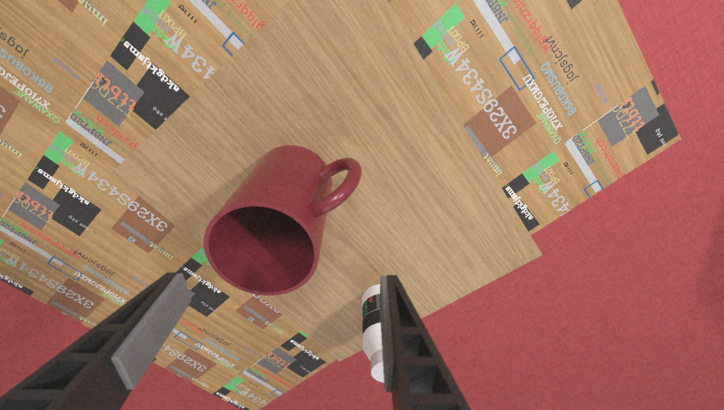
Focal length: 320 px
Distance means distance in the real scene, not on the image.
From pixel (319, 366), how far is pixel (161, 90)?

My estimate is 14.3 in.

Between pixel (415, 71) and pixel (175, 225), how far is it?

roughly 10.7 in

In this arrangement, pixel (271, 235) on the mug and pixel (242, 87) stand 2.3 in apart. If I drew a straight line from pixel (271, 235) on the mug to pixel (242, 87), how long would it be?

2.3 in

